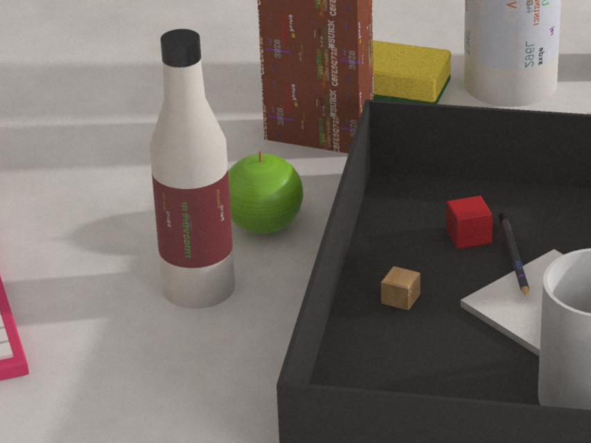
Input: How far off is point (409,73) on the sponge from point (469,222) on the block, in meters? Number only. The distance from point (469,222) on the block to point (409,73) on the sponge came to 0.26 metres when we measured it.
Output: 0.26
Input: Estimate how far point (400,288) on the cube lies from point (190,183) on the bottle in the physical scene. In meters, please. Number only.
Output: 0.2
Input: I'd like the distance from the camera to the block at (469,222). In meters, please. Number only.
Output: 1.71
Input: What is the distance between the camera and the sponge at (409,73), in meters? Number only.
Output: 1.92
